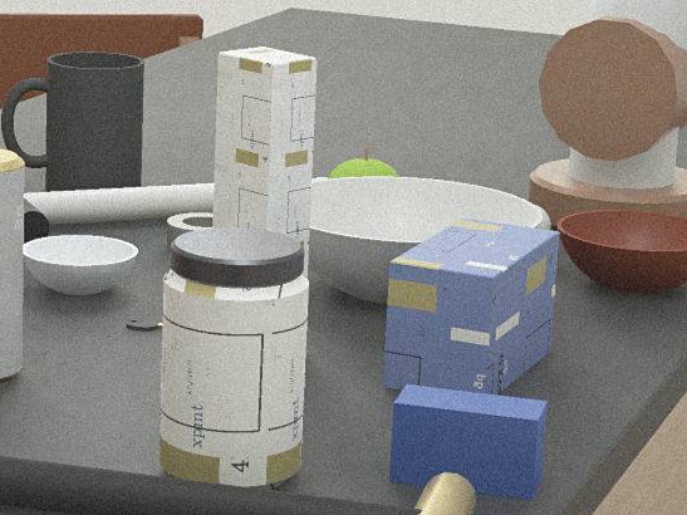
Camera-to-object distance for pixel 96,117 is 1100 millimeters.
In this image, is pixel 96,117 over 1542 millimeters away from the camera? No
